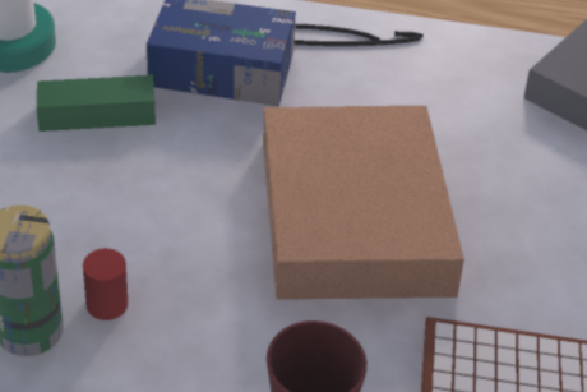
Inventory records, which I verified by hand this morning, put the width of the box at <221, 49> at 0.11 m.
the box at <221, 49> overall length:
0.16 m
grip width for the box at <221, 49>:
0.11 m
